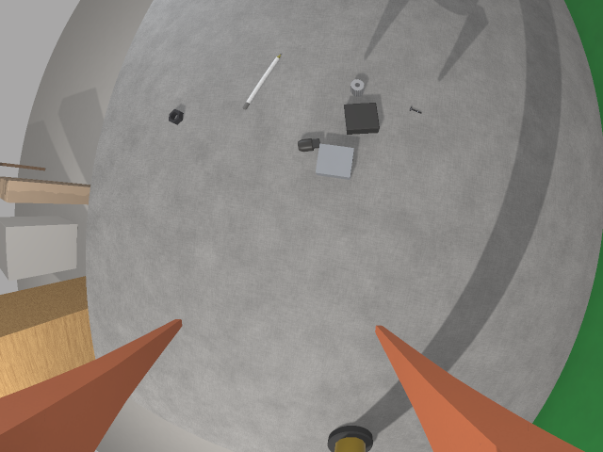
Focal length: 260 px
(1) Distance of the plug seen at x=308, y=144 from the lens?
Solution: Around 14 inches
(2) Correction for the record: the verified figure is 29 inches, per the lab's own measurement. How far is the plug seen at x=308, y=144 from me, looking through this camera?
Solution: 29 inches
